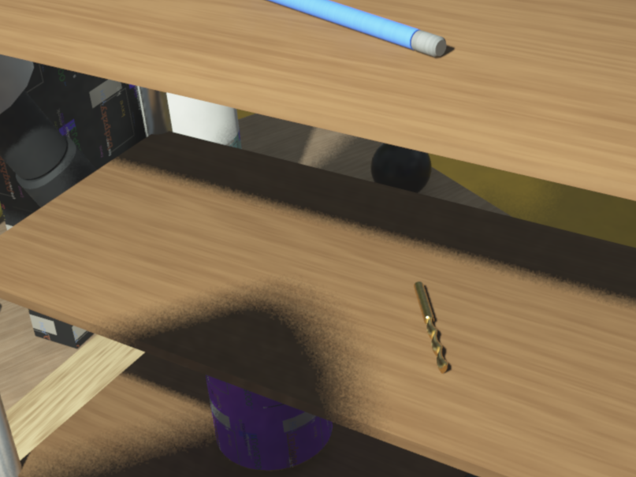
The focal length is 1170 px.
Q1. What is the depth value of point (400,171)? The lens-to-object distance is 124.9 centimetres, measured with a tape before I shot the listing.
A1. 124.9 centimetres

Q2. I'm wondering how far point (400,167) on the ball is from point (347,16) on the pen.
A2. roughly 74.7 centimetres

